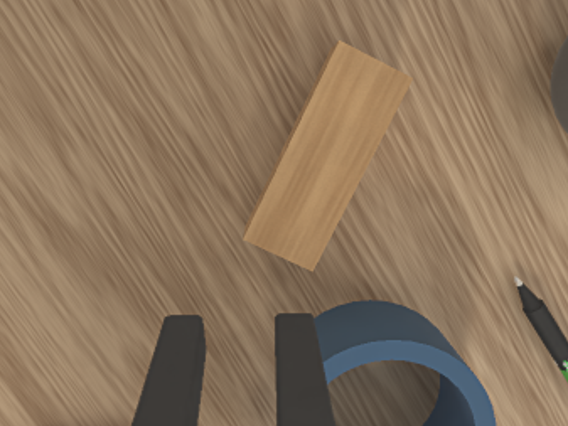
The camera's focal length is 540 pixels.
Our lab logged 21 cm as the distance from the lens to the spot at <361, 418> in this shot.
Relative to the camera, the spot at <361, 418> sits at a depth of 21 cm.
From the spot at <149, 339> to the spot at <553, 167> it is 16 cm.
